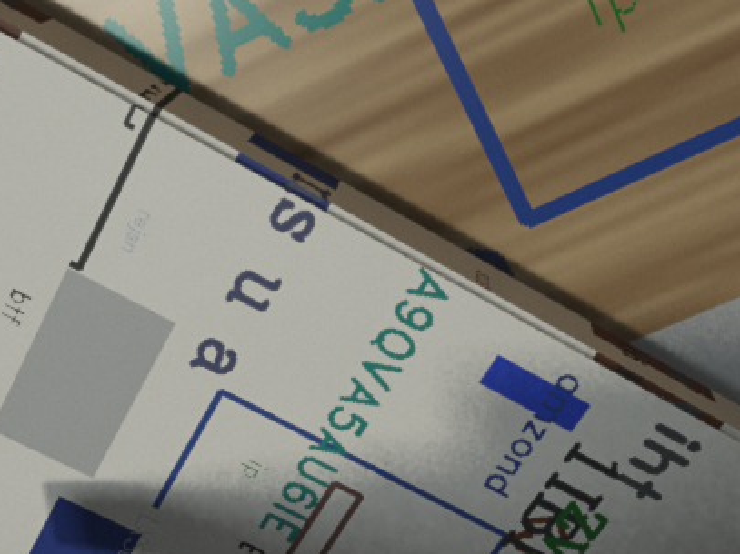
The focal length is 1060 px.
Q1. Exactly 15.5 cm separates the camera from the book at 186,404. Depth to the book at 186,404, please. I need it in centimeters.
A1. 15.5 cm

